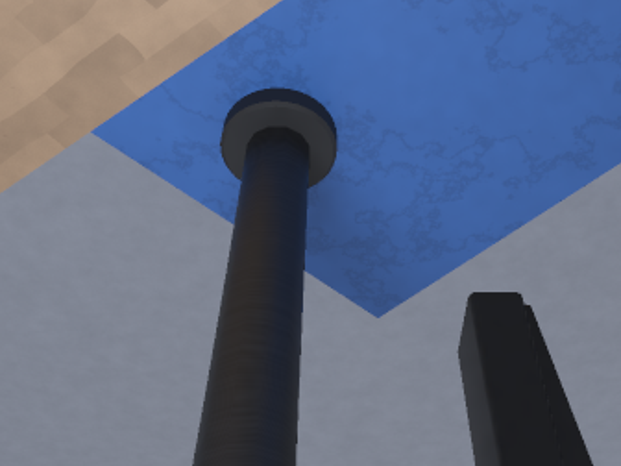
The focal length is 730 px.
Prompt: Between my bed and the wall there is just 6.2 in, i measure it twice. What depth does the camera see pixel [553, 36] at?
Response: ~19.9 in

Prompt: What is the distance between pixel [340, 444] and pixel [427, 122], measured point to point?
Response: ~87.7 in

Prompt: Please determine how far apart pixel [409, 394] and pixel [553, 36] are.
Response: ~79.6 in

